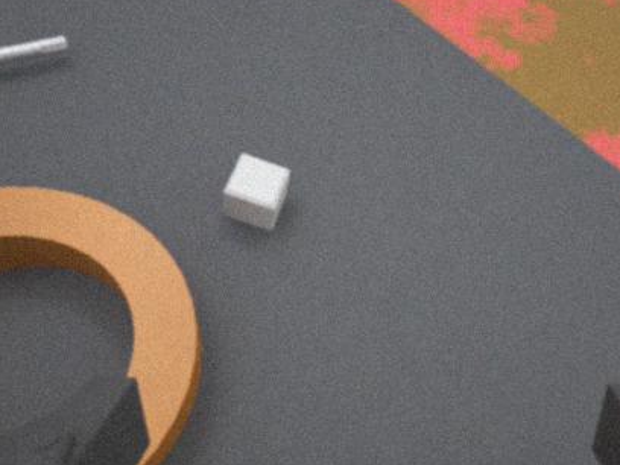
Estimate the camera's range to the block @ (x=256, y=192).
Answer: approx. 0.203 m
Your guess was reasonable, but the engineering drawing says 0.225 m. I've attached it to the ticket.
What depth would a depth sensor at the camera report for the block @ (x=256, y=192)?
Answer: 0.225 m
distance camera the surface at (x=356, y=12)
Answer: approx. 0.323 m
